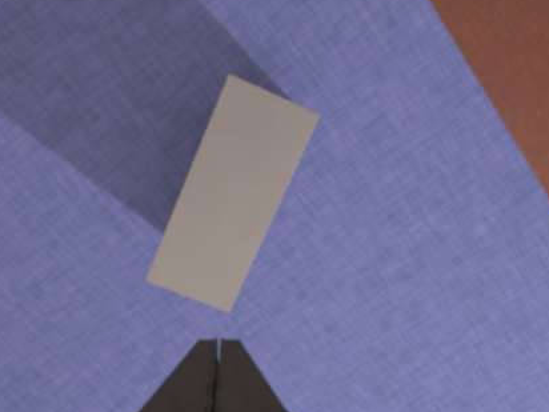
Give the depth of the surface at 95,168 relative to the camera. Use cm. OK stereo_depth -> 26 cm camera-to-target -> 26 cm.
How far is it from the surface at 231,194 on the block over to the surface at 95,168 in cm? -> 11.2 cm.
